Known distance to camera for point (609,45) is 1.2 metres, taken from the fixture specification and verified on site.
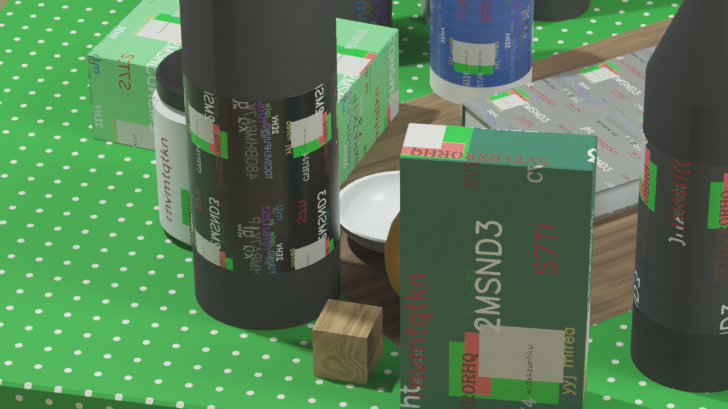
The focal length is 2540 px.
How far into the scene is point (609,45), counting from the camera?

1.2 metres

